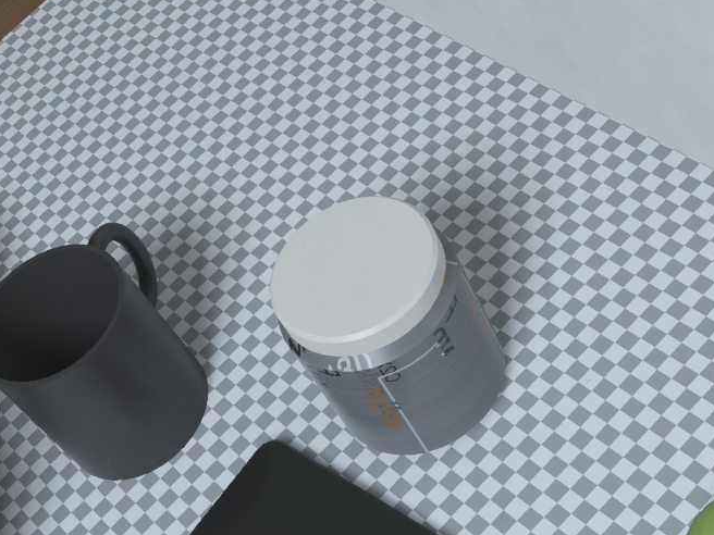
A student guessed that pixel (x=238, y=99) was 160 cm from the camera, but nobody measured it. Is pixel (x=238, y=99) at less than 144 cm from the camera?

Yes

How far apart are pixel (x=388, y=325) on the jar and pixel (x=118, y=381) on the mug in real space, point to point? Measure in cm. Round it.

About 16 cm

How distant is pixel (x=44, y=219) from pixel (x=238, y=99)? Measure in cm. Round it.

About 14 cm

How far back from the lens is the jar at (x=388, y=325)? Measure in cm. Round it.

About 63 cm

